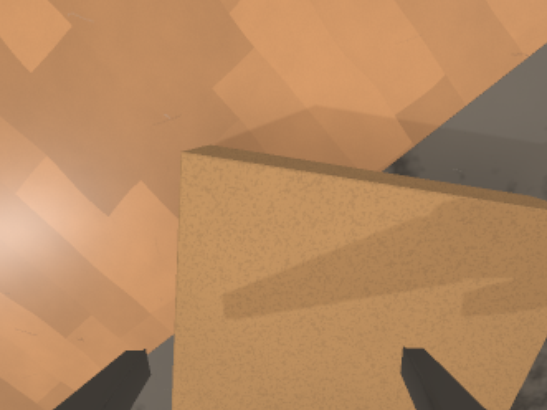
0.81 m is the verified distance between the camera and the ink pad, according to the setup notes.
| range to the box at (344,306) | 0.13 m |
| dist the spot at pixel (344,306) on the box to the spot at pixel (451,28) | 0.13 m |
